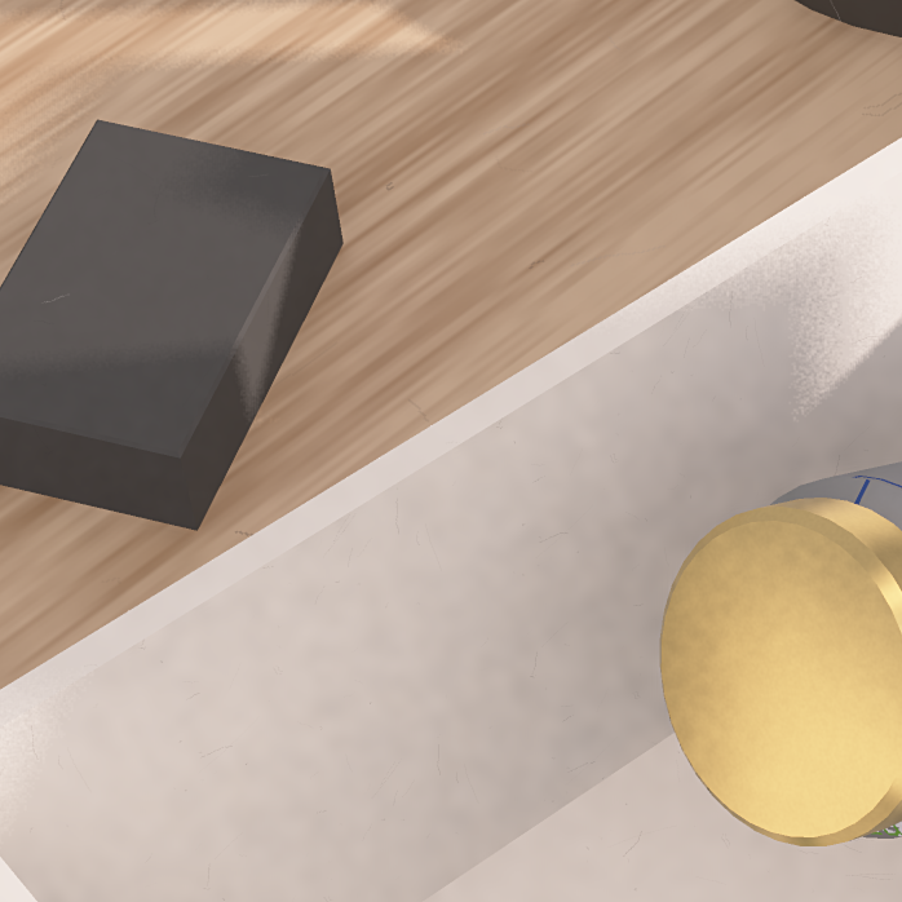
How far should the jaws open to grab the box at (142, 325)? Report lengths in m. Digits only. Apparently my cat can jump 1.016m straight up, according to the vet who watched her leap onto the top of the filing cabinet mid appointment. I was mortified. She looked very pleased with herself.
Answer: 0.058
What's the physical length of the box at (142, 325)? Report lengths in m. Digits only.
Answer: 0.085
